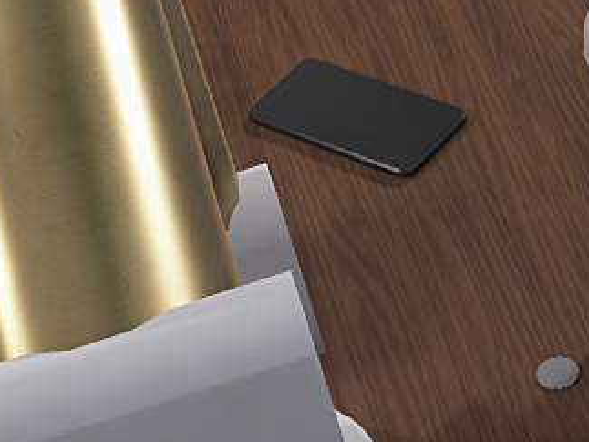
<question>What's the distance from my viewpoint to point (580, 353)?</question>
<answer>The camera is 115 centimetres from point (580, 353).</answer>
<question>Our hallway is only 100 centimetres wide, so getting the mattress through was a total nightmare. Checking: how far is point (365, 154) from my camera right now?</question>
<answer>Its depth is about 130.9 centimetres.</answer>
